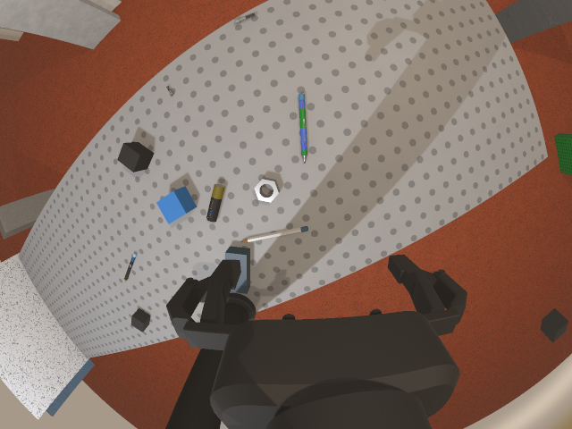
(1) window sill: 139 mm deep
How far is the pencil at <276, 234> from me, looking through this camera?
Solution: 469 mm
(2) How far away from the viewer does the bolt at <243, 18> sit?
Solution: 357 mm
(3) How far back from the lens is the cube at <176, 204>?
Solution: 429 mm
